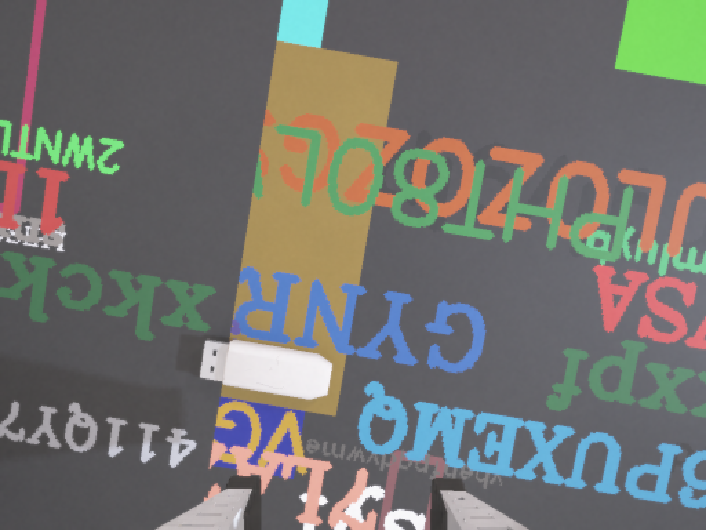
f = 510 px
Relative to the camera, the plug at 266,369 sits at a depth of 19 centimeters.
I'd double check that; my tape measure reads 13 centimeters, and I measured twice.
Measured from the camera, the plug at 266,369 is 13 centimeters away.
